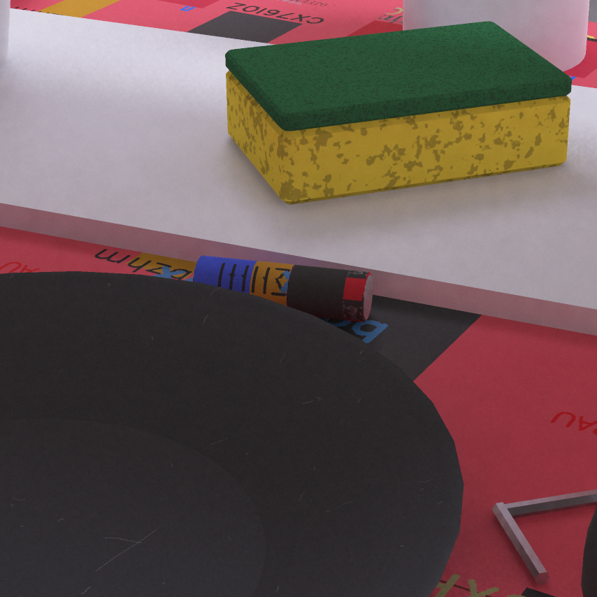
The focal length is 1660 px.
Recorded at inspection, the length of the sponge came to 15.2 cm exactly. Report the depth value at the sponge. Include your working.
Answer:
True size = 15.2 cm (your figure)
Endpoints: (227, 130), (569, 92)
Size in the image = √((569 − 227)² + (130 − 92)²) = 344 px
Depth = focal length × true size ÷ size in the image = 1660 × 15.2 ÷ 344 = 73.3 cm
